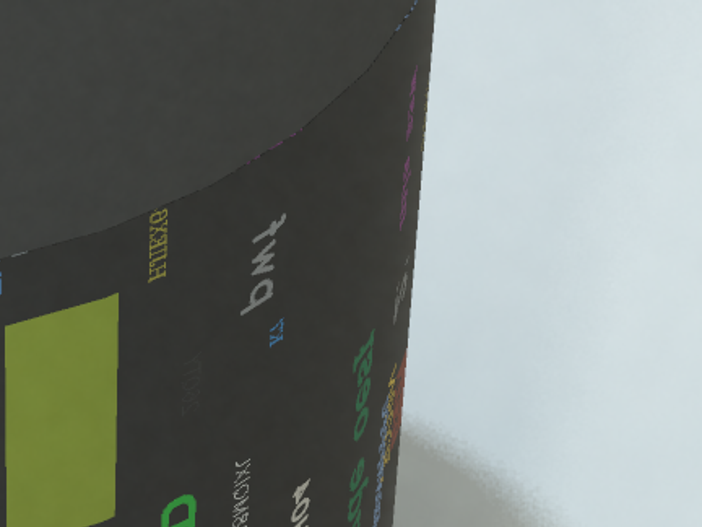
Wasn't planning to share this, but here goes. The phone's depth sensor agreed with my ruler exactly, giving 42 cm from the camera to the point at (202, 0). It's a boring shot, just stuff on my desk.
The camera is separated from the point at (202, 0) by 42 cm.
